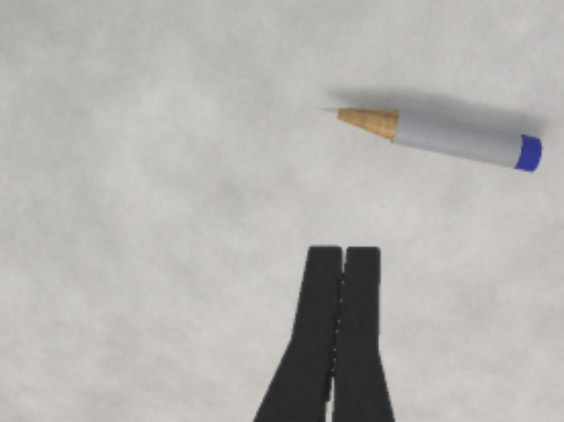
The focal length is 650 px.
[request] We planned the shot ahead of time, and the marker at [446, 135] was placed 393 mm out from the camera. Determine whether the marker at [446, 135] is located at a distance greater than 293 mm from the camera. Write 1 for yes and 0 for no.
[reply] 1
